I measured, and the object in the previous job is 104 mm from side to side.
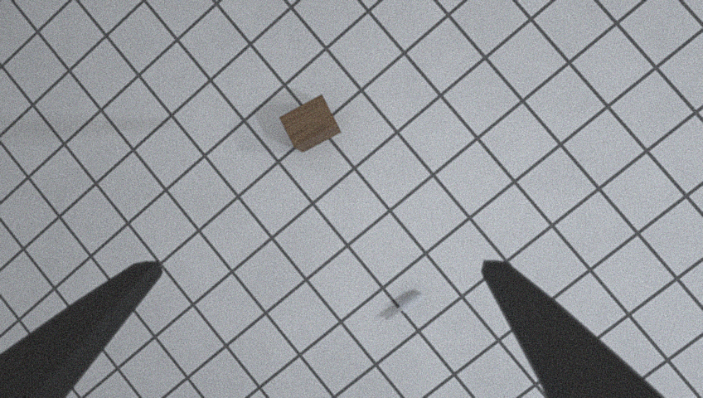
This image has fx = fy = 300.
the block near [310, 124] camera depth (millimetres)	250
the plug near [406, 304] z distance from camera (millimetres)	271
